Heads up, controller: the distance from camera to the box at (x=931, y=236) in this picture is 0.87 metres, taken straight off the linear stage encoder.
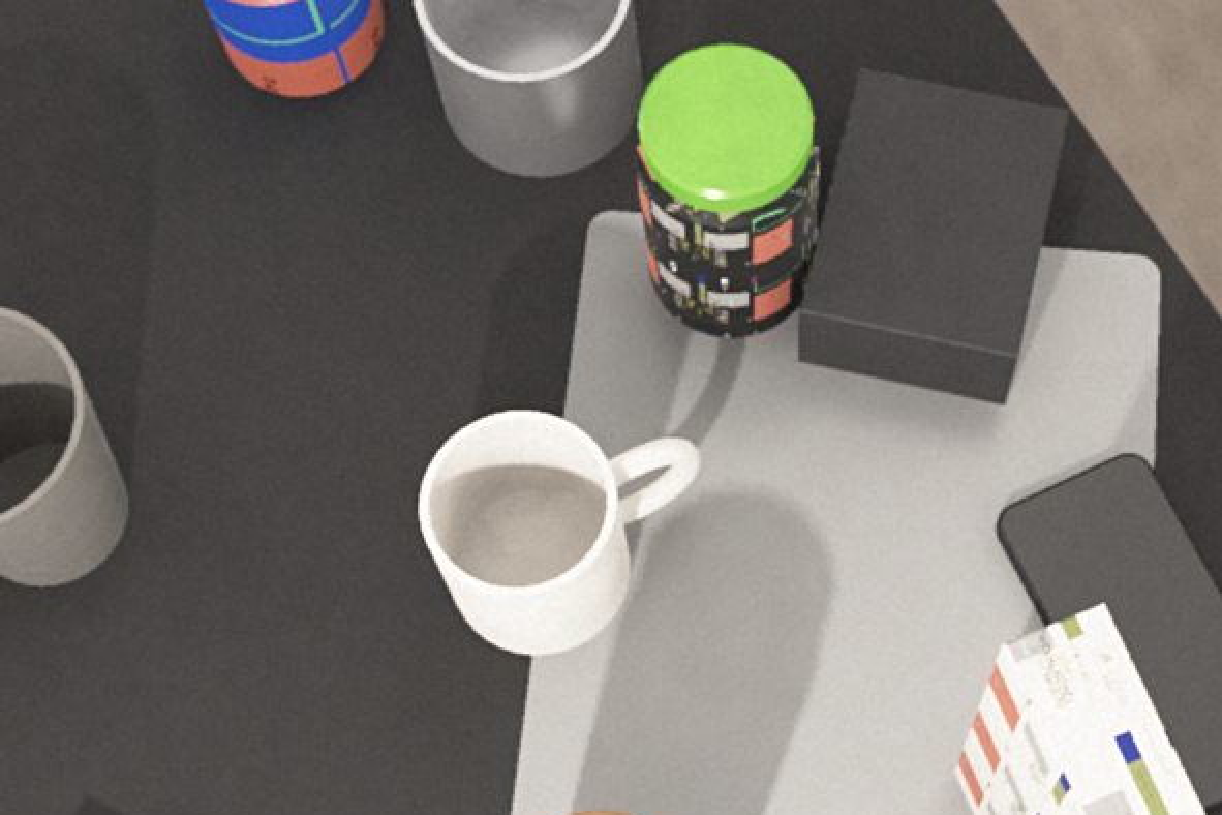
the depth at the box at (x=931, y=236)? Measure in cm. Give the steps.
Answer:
Depth = 87.0 cm (your figure)
Answer: 87.0 cm
